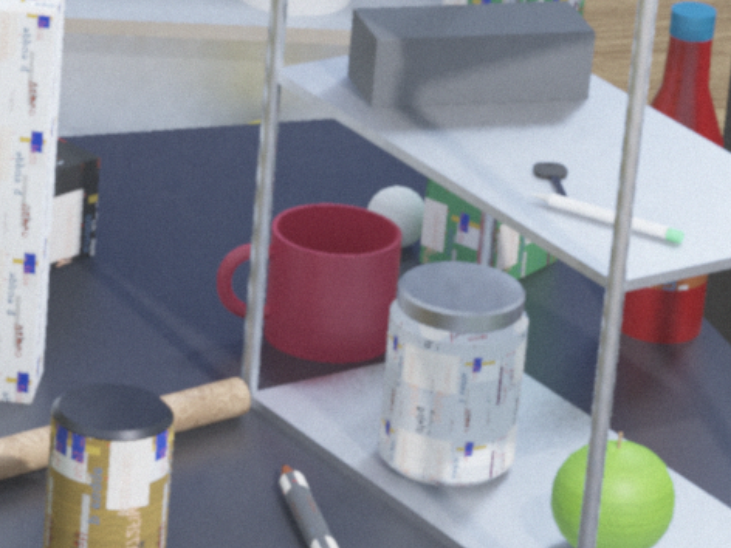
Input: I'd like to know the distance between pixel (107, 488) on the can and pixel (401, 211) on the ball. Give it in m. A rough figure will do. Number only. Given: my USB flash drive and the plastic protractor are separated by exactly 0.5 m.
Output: 0.6
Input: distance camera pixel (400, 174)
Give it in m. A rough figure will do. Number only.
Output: 3.7
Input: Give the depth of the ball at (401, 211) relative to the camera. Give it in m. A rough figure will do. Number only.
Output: 3.6
